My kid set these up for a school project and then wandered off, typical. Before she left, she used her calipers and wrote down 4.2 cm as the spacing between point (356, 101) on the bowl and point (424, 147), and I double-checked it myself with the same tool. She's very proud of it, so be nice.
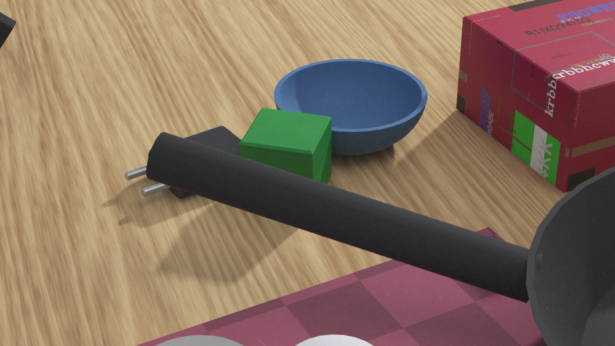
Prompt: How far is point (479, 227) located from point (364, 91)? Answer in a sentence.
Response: Measured in 3D, the distance from point (479, 227) to point (364, 91) is 10.2 cm.

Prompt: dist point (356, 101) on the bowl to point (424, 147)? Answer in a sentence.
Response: Taking depth into account, point (356, 101) on the bowl and point (424, 147) are 4.2 cm apart.

